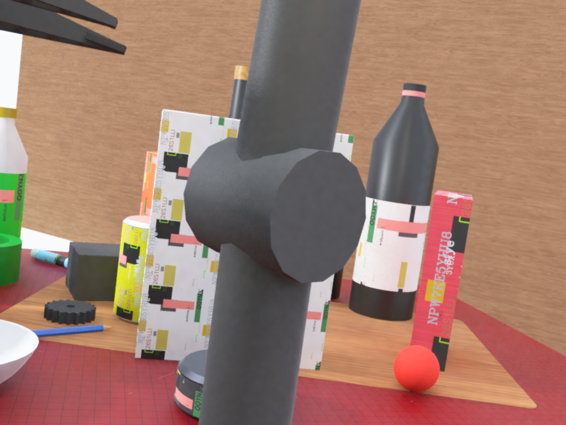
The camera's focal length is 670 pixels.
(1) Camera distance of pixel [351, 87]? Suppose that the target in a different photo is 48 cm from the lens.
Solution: ~421 cm
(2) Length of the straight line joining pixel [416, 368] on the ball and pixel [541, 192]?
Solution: ~332 cm
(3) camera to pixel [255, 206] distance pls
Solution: ~32 cm
